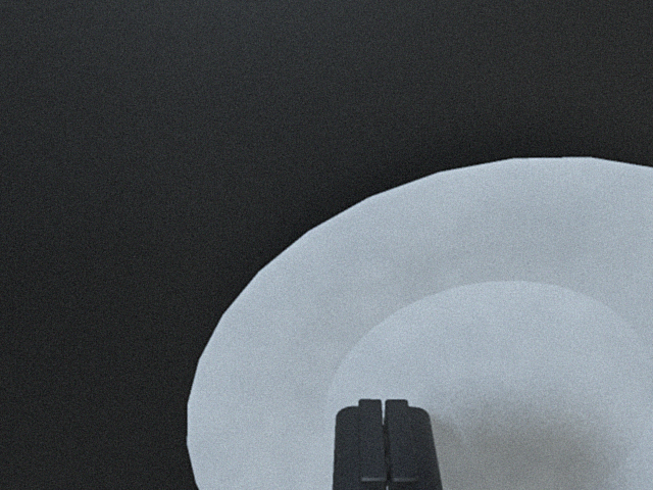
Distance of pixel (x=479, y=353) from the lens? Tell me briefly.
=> About 185 millimetres.
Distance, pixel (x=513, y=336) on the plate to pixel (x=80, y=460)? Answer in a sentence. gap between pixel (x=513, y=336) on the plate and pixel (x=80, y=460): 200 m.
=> It looks closer to 202 millimetres, so I'd double-check that 200 m.
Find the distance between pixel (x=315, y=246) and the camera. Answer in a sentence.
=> I'd say 147 millimetres.
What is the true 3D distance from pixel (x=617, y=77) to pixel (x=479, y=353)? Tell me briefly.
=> Roughly 108 millimetres in a straight line.
